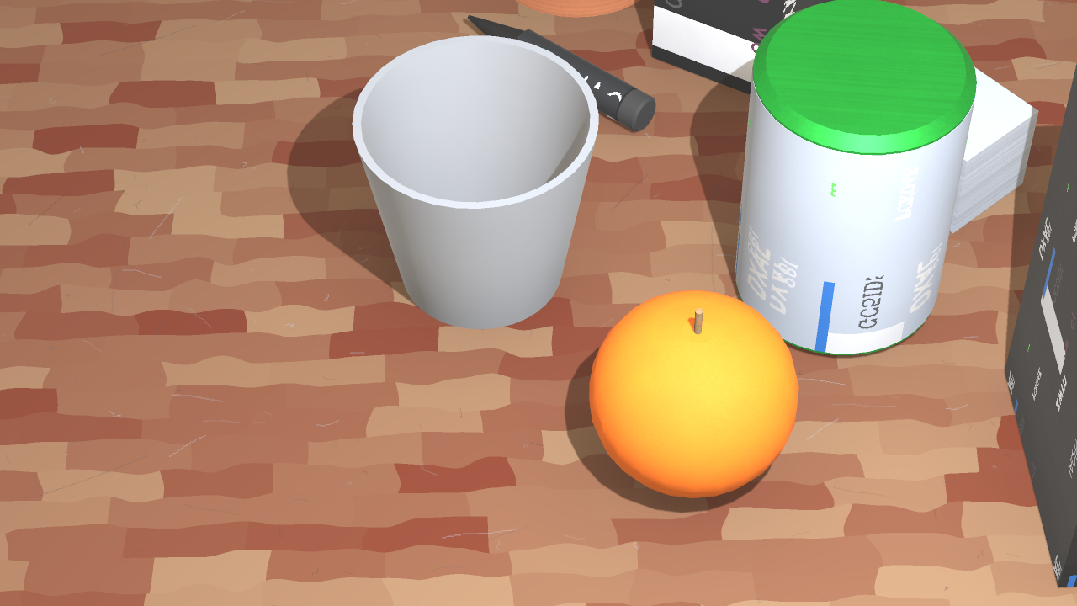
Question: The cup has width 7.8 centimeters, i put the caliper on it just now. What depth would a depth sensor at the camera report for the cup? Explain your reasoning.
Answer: Real size = 7.8 cm (from the question)
Endpoints: (358, 151), (578, 206)
Size in pixels = √((578 − 358)² + (206 − 151)²) = 227 px
Focal length ≈ 2230 px
Distance from the camera = focal length × real size / size in pixels = 2230 × 7.8 / 227 = 76.6 cm
